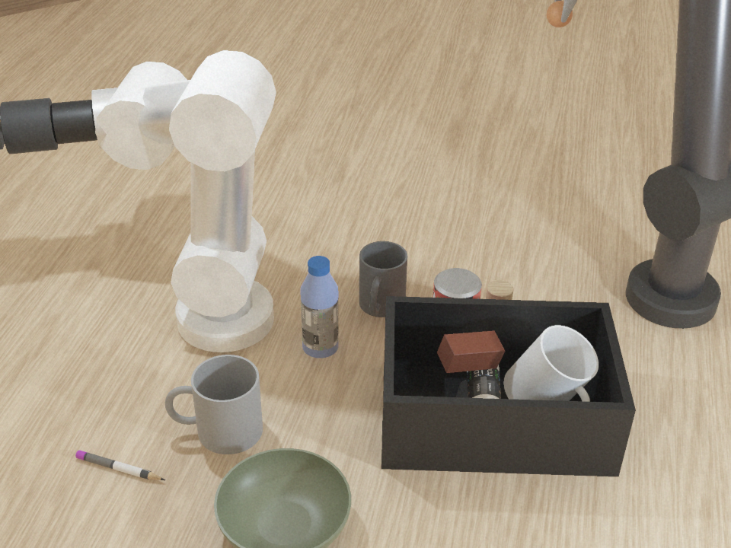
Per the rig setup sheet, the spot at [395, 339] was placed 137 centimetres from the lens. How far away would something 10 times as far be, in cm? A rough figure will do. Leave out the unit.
1370
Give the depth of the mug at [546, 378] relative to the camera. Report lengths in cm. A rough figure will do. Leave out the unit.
124
